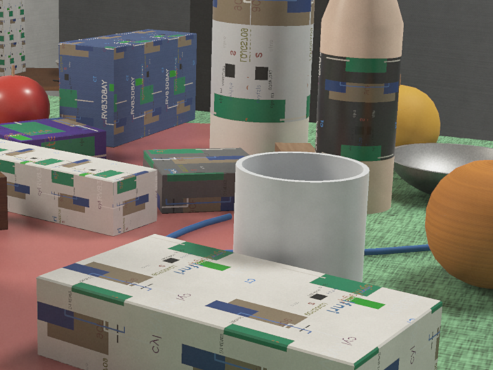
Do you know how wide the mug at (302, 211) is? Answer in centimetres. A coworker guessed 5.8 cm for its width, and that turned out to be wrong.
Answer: 6.9 cm.
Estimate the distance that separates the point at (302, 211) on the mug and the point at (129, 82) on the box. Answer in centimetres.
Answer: 47.4 cm.
